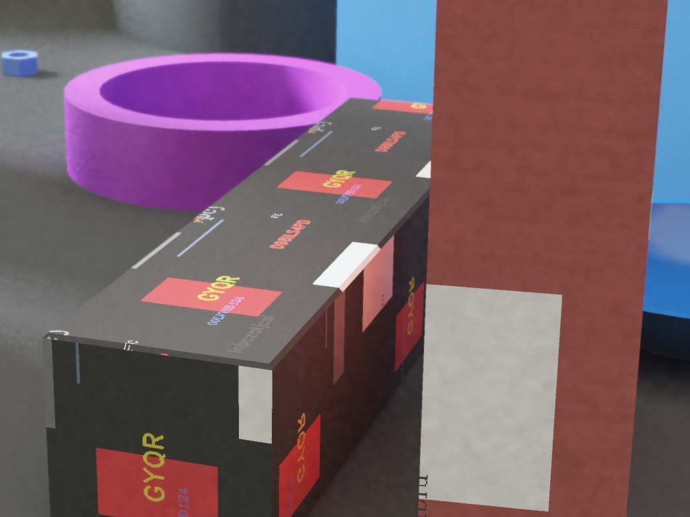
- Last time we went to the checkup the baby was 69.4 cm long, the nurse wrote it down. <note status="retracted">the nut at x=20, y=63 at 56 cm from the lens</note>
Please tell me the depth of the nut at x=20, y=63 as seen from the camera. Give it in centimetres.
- 63.4 cm
